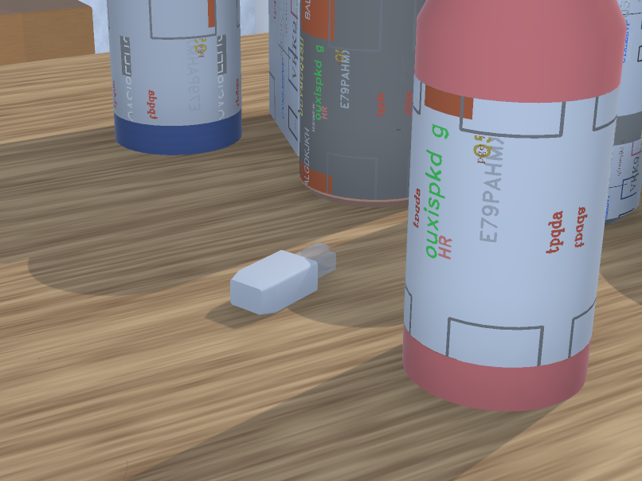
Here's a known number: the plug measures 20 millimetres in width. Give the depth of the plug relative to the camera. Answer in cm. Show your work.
Actual size = 2.0 cm, as given
Edges: (271, 254), (295, 301)
Apparent size = sqrt((295 - 271)^2 + (301 - 254)^2) = 53 px
Focal length ≈ 1150 px
Depth = focal length * actual size / apparent size = 1150 * 2.0 / 53 = 43.4 cm
